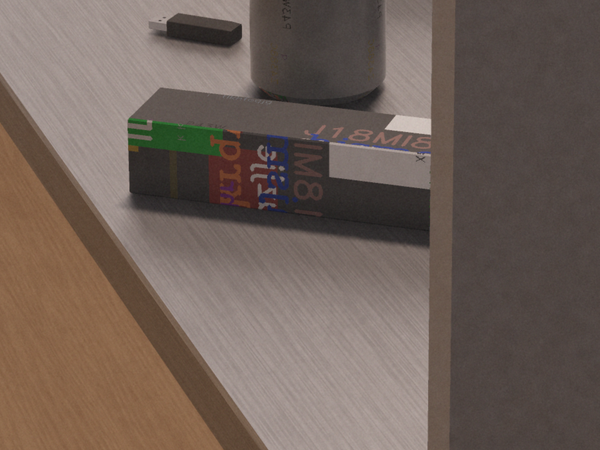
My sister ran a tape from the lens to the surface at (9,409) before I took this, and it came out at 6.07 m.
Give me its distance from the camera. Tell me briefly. The depth of the surface at (9,409) is 6.07 m.
